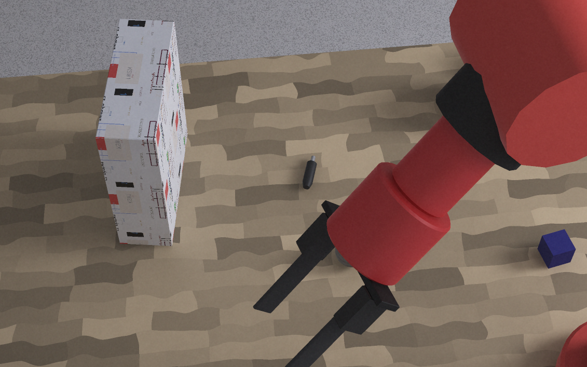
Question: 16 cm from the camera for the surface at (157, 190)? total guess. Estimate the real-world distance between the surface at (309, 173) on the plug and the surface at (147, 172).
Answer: Around 23.9 cm, point to point.

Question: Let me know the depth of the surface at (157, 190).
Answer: I'd say 115.1 cm.

